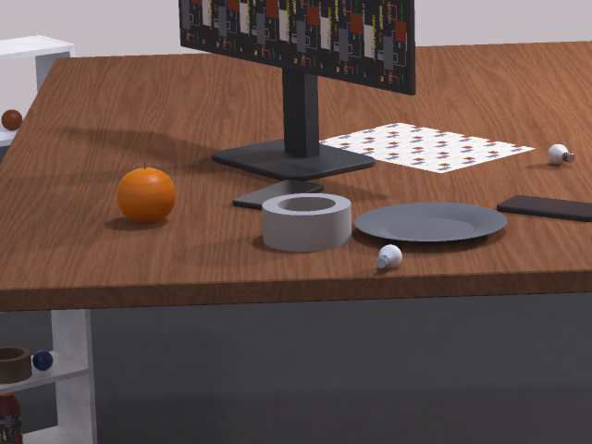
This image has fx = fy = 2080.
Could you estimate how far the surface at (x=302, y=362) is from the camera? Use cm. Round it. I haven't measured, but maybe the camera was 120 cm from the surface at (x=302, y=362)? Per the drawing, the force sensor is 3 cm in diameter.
about 488 cm
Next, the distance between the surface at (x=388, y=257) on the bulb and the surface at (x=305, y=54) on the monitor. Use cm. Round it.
about 59 cm
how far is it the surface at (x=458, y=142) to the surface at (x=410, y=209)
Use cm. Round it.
about 46 cm
